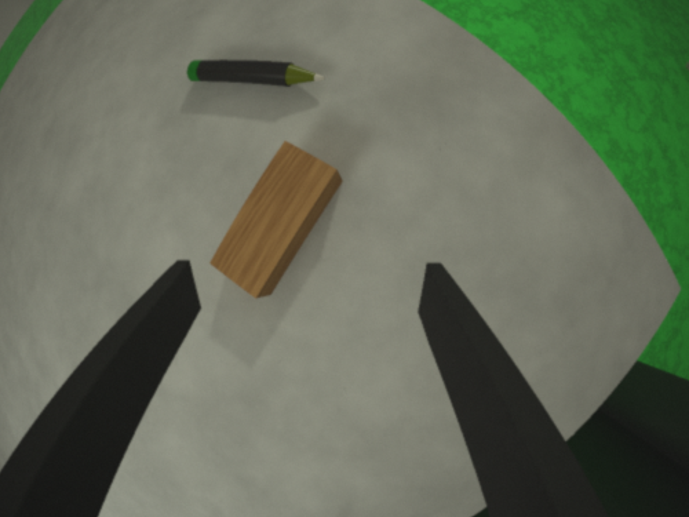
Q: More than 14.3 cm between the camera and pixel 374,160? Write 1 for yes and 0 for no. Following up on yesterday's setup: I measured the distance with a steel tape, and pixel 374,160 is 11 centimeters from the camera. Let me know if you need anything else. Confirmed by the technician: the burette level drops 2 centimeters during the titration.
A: 0
